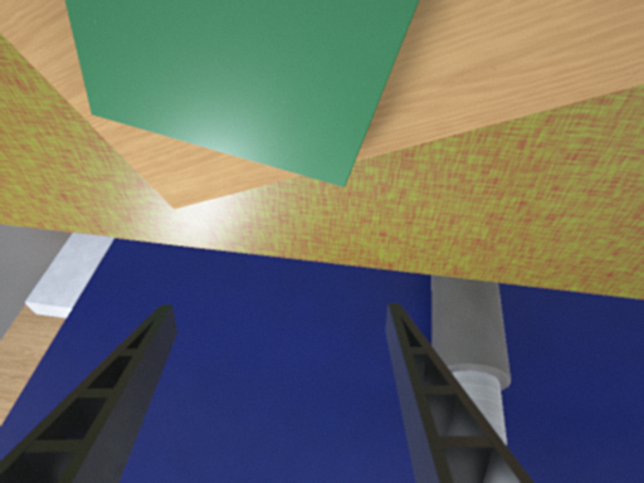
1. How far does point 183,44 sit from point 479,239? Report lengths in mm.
Looks like 260 millimeters.
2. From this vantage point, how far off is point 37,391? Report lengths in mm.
That's 581 millimeters.
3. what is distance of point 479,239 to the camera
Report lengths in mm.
It's 348 millimeters away.
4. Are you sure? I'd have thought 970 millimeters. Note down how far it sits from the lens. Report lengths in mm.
Roughly 348 millimeters.
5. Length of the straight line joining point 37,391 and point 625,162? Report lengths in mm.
That's roughly 711 millimeters.
